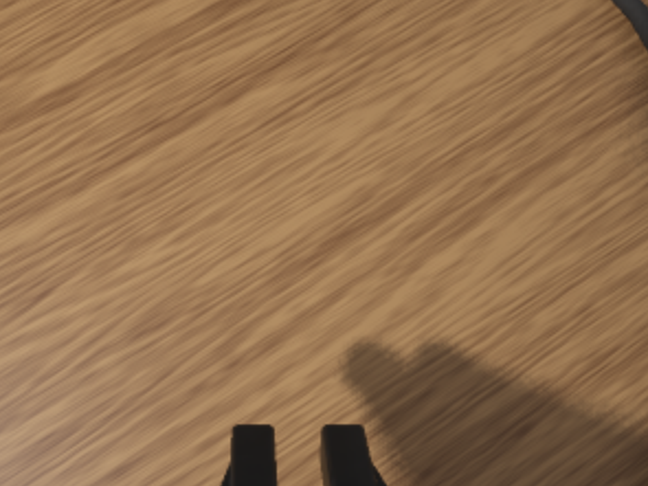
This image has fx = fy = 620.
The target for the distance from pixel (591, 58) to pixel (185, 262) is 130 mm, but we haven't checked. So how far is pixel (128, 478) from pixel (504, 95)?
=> 159 mm
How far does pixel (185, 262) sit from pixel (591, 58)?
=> 143 mm
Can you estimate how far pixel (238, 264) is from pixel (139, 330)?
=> 34 mm
